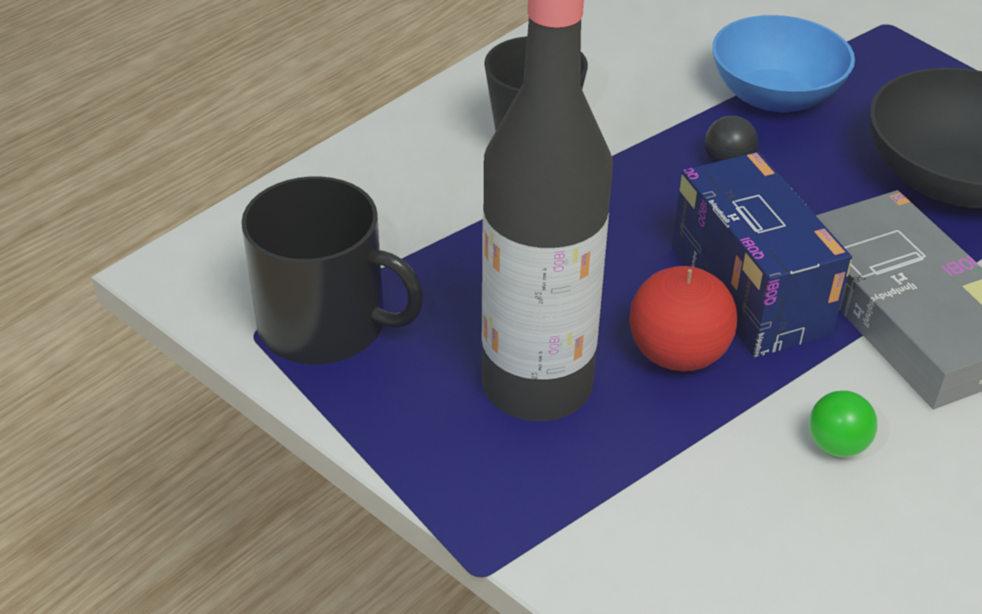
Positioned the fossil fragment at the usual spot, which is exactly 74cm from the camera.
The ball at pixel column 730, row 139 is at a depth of 105.8cm.
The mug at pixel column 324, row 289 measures 10.1cm across.
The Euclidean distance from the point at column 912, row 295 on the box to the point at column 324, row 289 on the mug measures 40.3cm.
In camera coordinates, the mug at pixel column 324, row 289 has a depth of 87.6cm.
